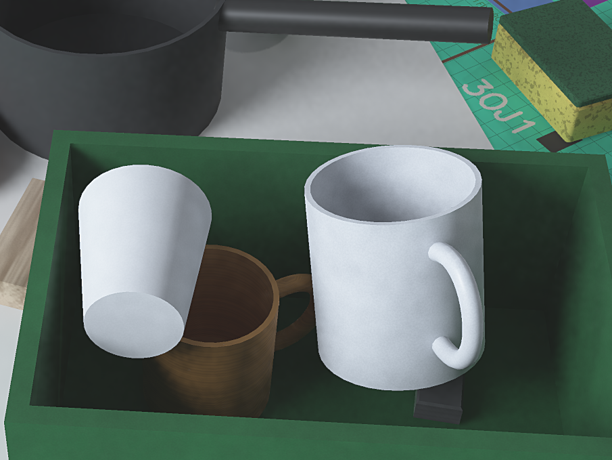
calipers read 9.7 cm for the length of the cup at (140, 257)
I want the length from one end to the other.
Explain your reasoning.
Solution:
Actual size: about 9.7 cm (given)
So the length is 9.7 cm.
